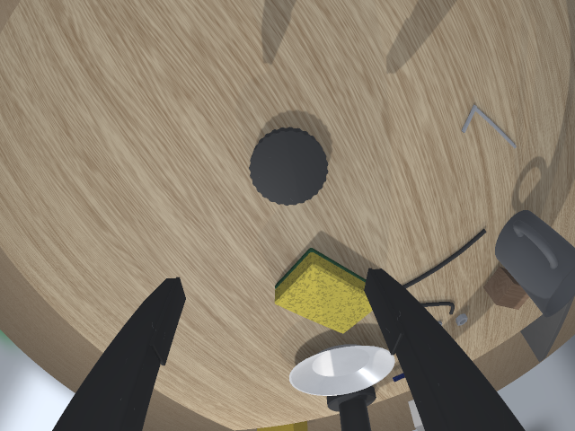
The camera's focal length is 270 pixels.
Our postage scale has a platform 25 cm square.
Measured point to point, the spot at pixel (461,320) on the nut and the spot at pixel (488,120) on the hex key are 27 cm apart.
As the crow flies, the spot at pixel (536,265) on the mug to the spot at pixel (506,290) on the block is 8 cm.
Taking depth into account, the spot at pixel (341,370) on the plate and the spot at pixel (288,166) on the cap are 32 cm apart.
